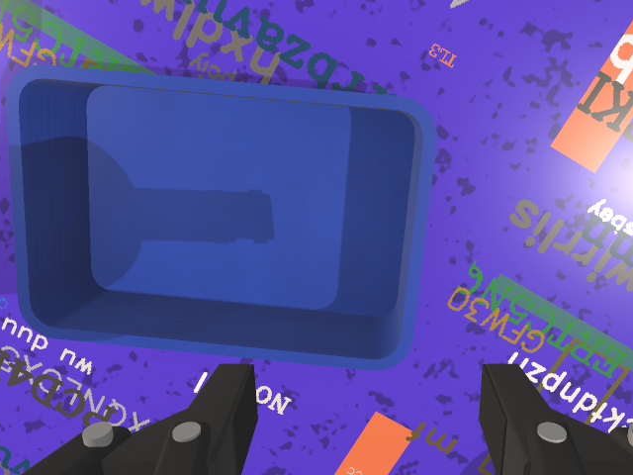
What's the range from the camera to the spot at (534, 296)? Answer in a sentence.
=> The range from the camera to the spot at (534, 296) is 23.6 centimetres.
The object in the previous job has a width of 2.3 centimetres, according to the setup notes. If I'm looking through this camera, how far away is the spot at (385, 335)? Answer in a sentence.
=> Measured from the camera, the spot at (385, 335) is 22 centimetres away.
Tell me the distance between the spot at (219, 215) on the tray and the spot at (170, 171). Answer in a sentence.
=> Between the spot at (219, 215) on the tray and the spot at (170, 171), the distance is 2.8 centimetres.
